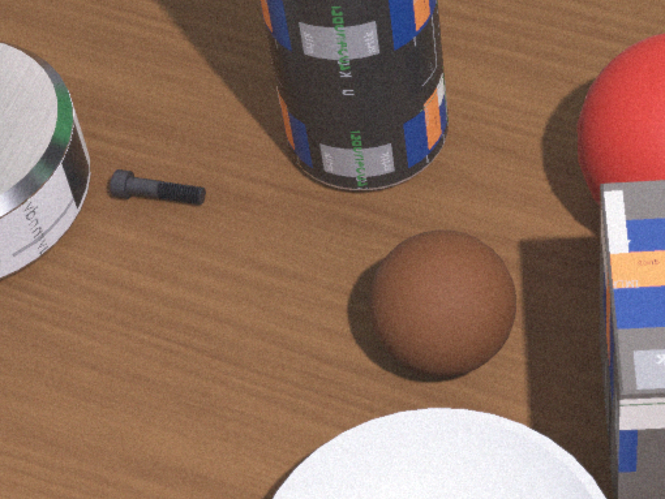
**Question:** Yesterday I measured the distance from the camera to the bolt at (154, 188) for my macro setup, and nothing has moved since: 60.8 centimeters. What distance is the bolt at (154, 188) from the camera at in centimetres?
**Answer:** The depth of the bolt at (154, 188) is 60.8 centimeters.

